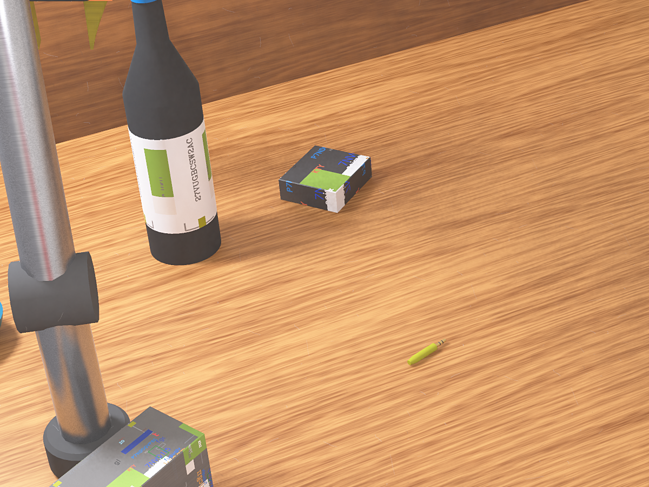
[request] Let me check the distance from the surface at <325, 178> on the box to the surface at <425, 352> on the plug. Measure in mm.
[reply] approx. 301 mm
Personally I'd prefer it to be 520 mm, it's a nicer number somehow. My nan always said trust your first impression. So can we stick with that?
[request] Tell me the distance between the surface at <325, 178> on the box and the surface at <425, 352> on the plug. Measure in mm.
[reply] approx. 301 mm
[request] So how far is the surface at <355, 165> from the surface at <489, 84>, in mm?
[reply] approx. 284 mm
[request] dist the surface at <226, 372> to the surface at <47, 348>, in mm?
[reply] approx. 219 mm
